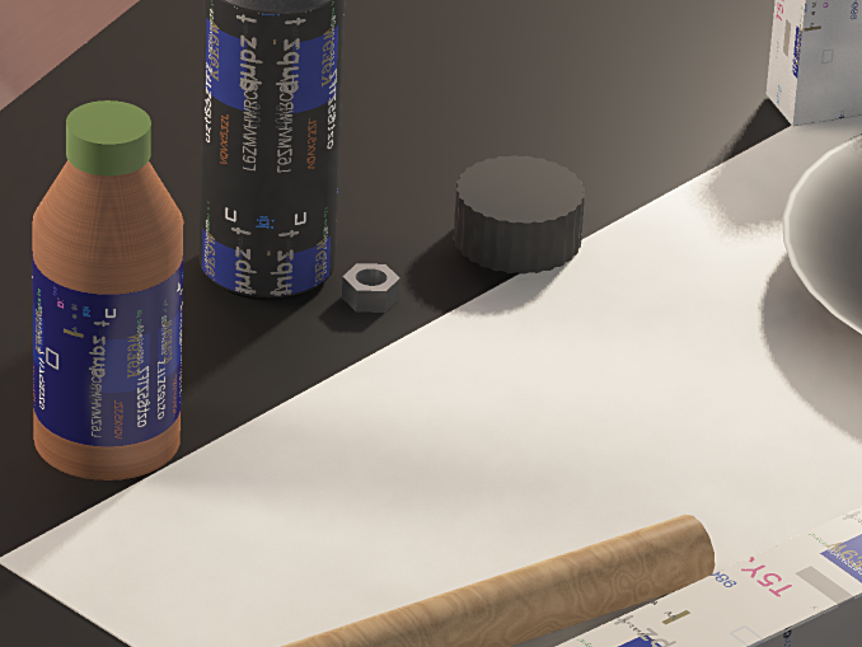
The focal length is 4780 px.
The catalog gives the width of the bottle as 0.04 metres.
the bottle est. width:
0.04 metres
